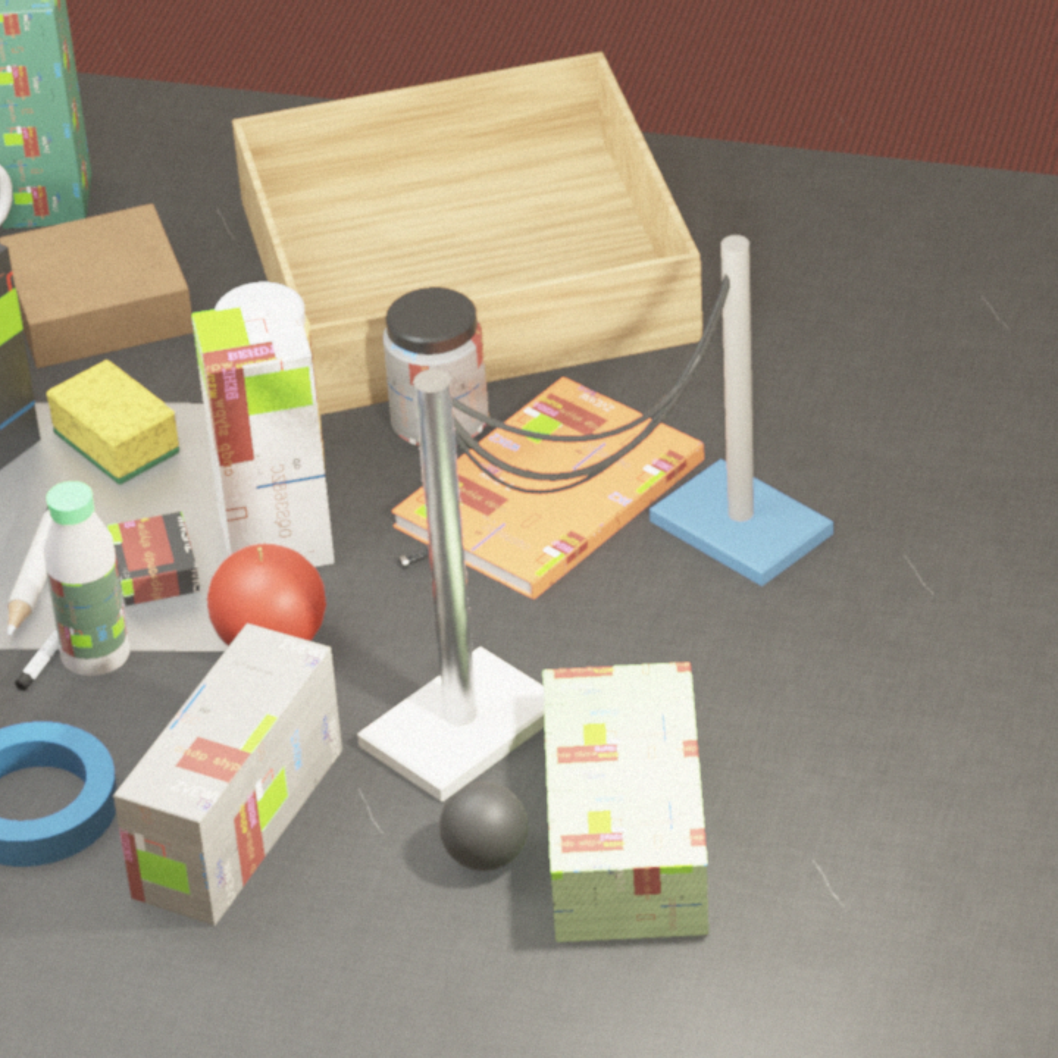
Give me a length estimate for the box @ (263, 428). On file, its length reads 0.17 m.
It's 0.17 m long.
